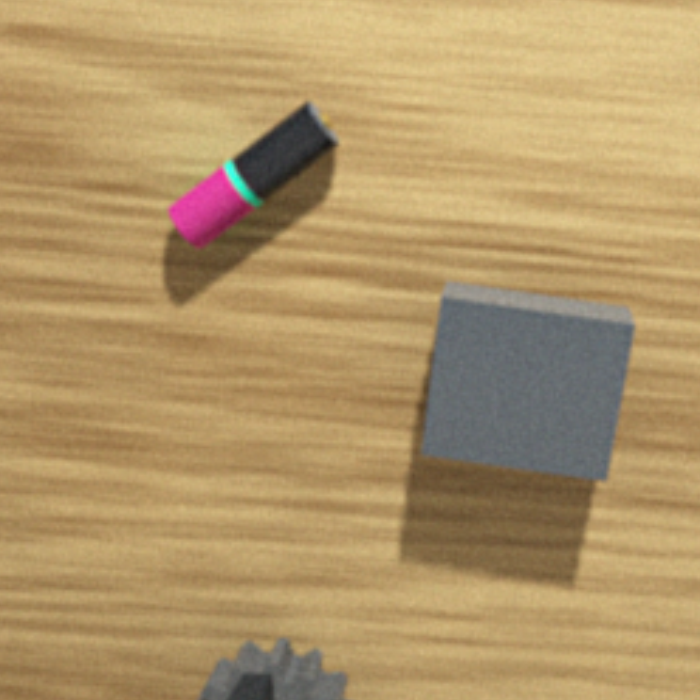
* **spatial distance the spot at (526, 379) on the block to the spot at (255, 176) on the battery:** 9.2 cm
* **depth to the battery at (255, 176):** 34.1 cm
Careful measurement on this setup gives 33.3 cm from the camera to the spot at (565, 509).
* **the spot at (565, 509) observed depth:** 33.3 cm
